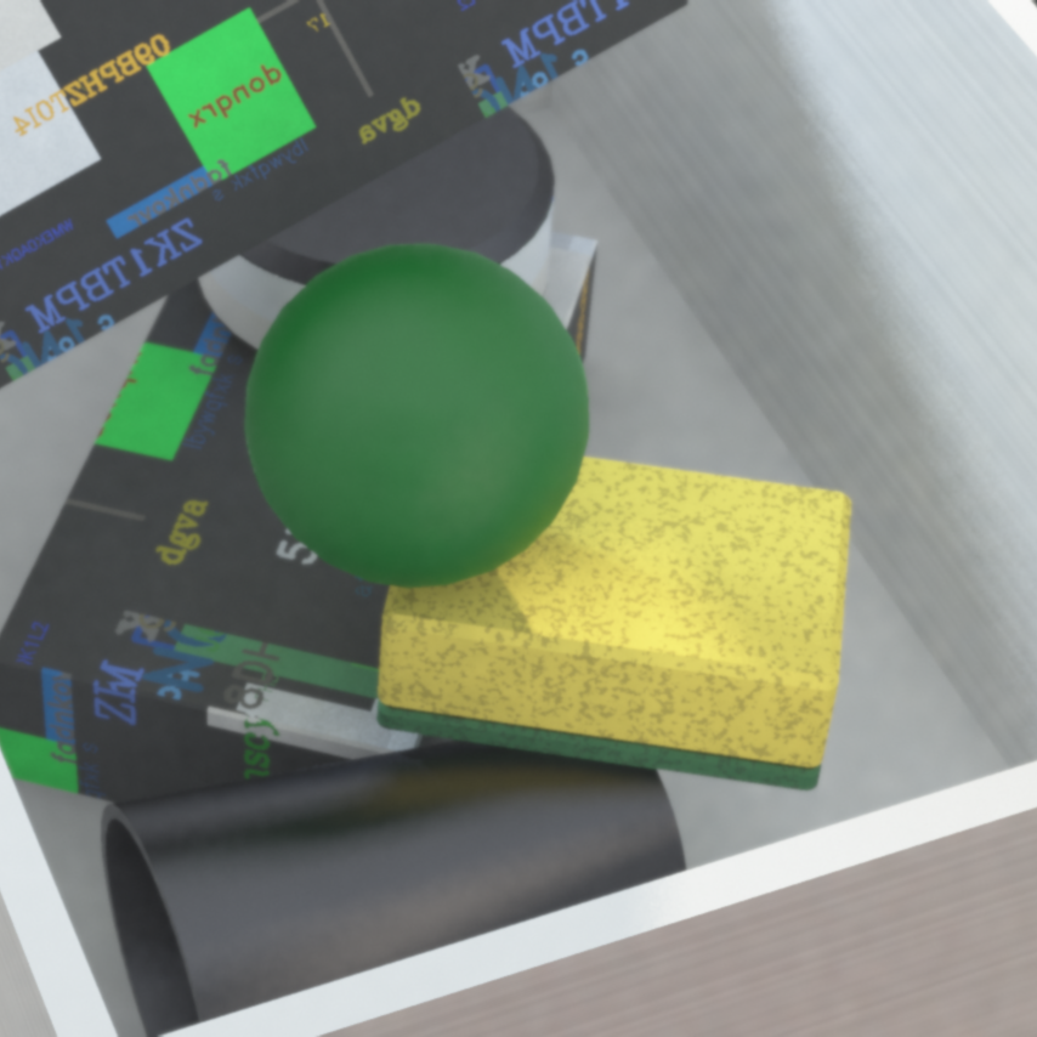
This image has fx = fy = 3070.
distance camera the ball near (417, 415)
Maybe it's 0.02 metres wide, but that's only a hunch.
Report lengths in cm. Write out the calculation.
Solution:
Physical span ≈ 6.5 cm
Edges: (268, 504), (563, 327)
Span in the image = √((563 - 268)² + (504 - 327)²) = 344 px
Depth = focal length × physical span / span in the image = 3070 × 6.5 / 344 = 58.0 cm
